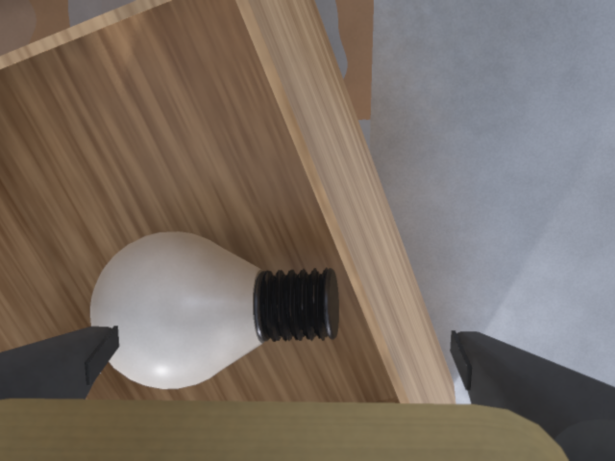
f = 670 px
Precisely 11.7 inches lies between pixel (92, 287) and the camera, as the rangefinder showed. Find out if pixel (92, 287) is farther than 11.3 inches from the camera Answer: yes
